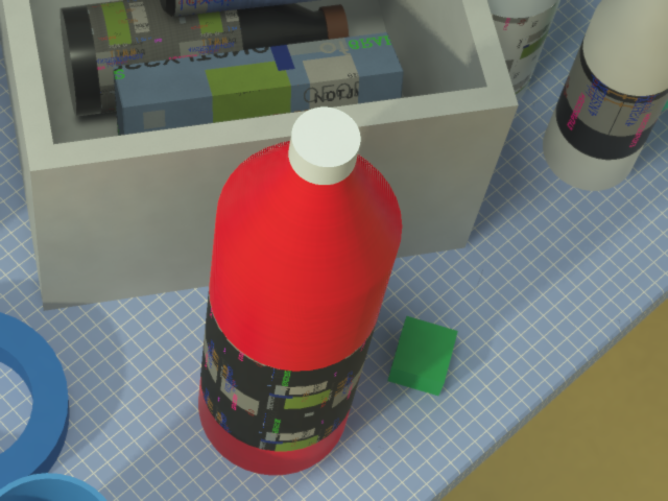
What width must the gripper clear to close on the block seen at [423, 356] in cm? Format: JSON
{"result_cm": 3.2}

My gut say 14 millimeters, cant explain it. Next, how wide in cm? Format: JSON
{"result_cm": 3.2}

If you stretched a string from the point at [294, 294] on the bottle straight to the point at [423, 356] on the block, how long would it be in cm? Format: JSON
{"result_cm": 24.5}

